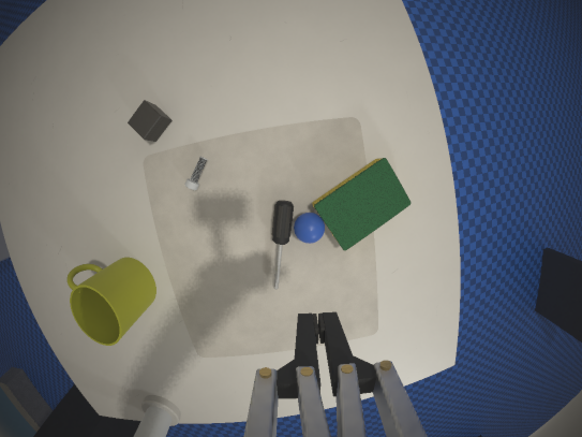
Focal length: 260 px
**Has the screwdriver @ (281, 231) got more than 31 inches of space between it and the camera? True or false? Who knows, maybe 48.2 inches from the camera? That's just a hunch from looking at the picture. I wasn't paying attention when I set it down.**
false

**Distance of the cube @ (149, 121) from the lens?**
11.3 inches

